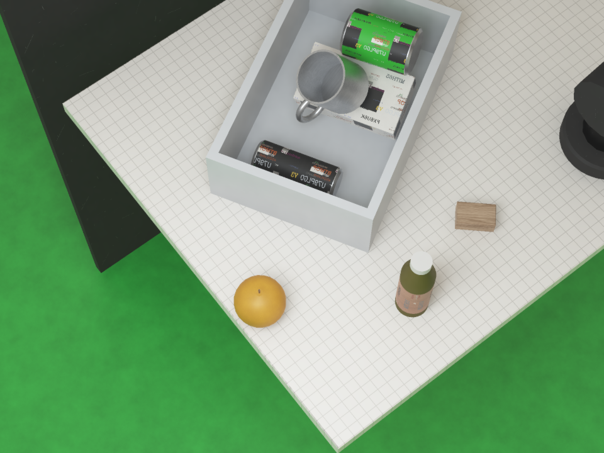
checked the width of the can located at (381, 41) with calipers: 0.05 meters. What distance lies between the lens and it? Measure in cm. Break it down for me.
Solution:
Real span: about 5.0 cm (your figure)
Endpoints: (373, 64), (388, 18)
Span in pixels = sqrt((388 - 373)^2 + (64 - 18)^2) = 48 px
Focal length: about 1250 px
Depth = focal length * real span / span in pixels = 1250 * 5.0 / 48 = 130.2 cm
